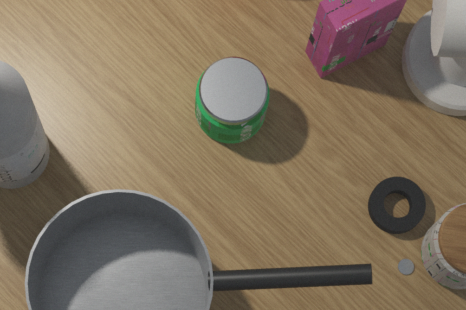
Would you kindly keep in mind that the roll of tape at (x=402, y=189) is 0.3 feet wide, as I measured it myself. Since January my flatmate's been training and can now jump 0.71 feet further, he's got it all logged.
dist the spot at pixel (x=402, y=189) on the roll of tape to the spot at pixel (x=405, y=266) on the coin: 0.4 feet
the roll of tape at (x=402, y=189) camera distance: 7.2 feet
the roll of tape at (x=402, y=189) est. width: 0.3 feet
